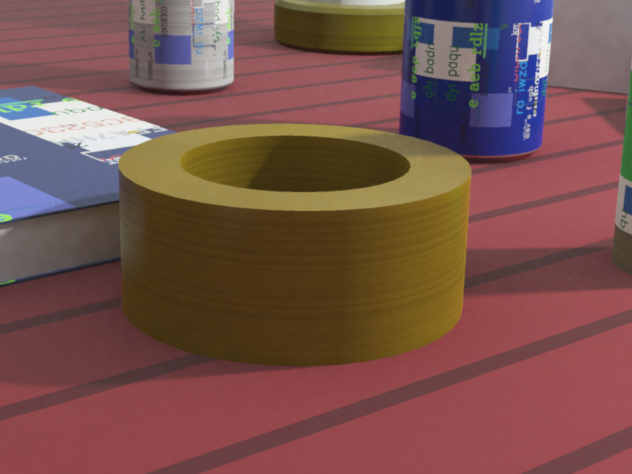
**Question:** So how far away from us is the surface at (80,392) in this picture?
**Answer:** 33.6 centimeters

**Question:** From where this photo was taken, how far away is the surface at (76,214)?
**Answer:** 42.9 centimeters

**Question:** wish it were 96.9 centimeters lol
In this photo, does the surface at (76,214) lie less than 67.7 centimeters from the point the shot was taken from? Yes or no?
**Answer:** yes

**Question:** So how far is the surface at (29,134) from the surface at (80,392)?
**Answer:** 22.5 centimeters

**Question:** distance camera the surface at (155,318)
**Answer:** 37.1 centimeters

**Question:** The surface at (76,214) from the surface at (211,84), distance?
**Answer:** 33 centimeters

